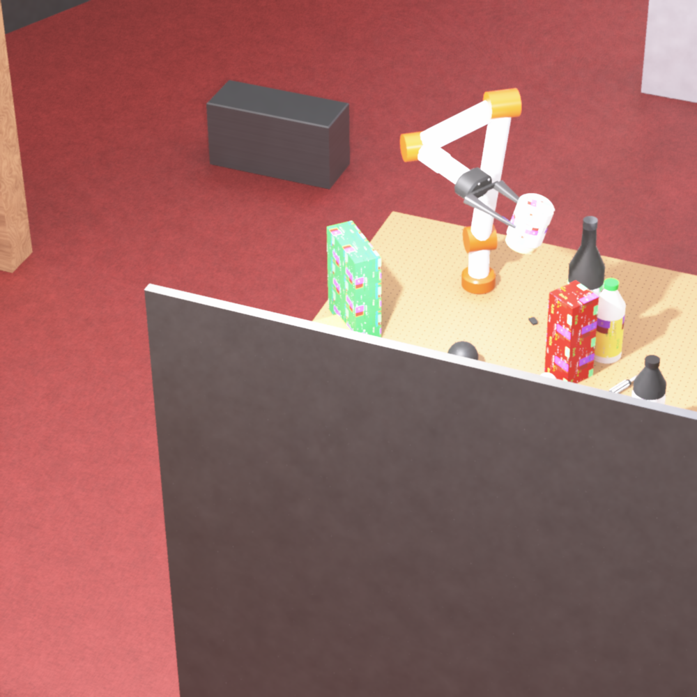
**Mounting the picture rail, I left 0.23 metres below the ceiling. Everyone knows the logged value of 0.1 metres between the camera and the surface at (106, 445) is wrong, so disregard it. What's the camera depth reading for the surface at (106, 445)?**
~5.22 metres

